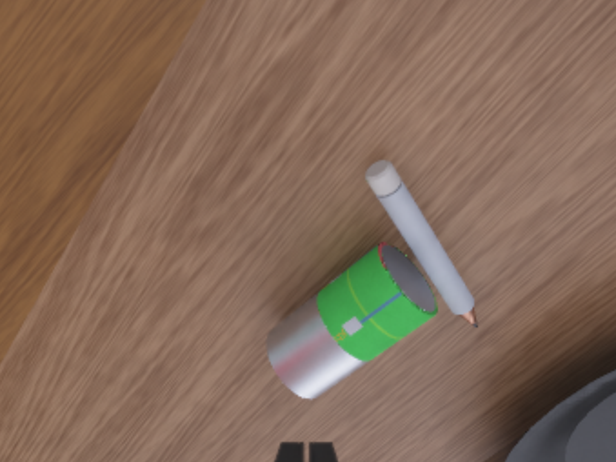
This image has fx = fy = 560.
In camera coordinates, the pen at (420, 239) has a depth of 20.4 cm.
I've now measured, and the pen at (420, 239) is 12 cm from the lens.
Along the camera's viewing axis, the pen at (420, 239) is 12 cm out.
